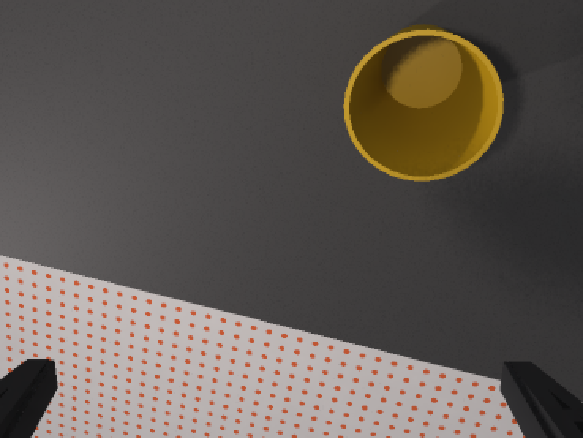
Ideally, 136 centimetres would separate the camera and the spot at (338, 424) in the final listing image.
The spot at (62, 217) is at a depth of 56 centimetres.
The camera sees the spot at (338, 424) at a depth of 178 centimetres.
